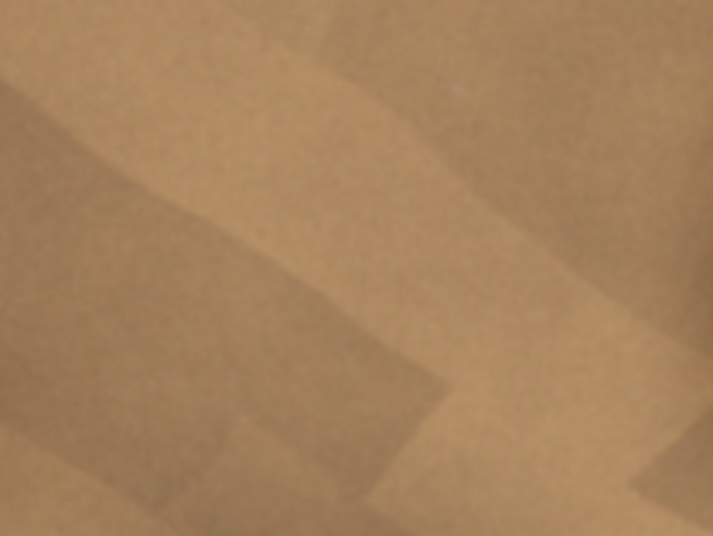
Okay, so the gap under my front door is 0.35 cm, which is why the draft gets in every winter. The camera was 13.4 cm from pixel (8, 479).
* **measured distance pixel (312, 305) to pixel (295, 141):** 2.2 cm.
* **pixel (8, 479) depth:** 13.4 cm.
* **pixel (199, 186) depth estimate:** 12.2 cm.
